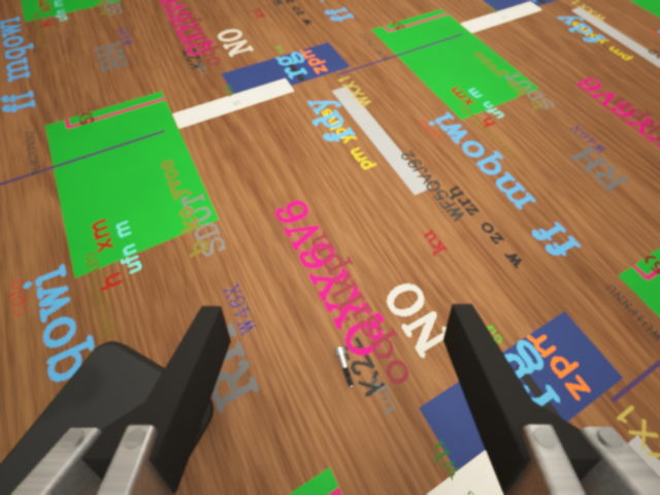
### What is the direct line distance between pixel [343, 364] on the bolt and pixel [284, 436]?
0.045 metres.

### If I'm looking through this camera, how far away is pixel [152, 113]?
0.246 metres.

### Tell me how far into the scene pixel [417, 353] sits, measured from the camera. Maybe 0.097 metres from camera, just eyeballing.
0.17 metres.

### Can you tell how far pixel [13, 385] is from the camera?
0.157 metres.

